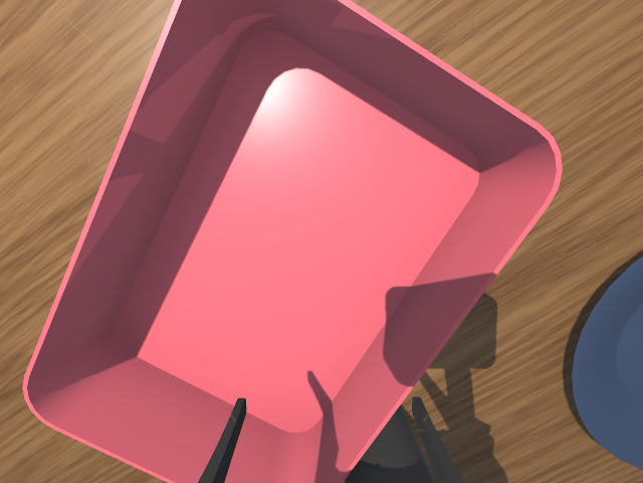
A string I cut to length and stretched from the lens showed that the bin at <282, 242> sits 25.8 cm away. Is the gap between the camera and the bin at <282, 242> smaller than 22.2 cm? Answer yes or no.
No.

